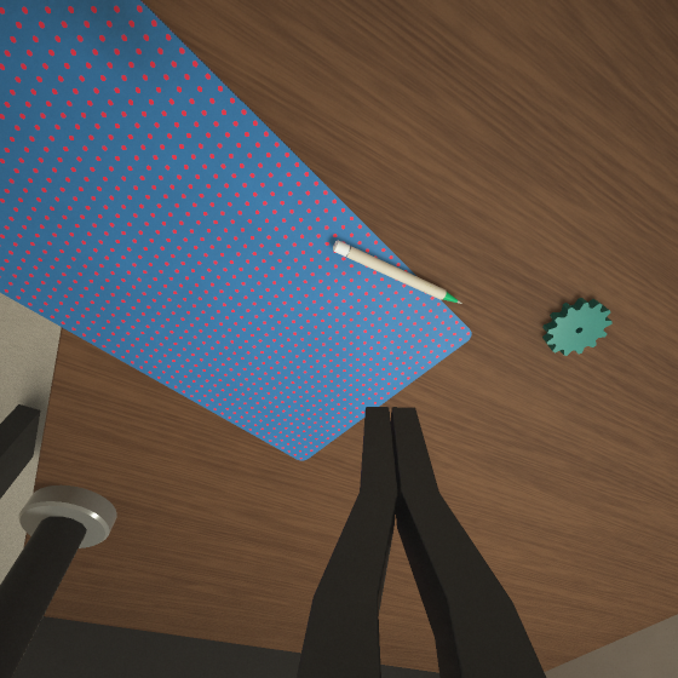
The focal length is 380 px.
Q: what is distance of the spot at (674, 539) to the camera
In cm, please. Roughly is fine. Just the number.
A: 52
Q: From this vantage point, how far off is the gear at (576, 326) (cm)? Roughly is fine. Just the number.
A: 30
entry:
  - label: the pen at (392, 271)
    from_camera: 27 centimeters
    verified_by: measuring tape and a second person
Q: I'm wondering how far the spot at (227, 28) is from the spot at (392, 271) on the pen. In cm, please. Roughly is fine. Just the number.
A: 17
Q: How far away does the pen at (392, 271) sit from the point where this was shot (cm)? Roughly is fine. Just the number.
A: 27
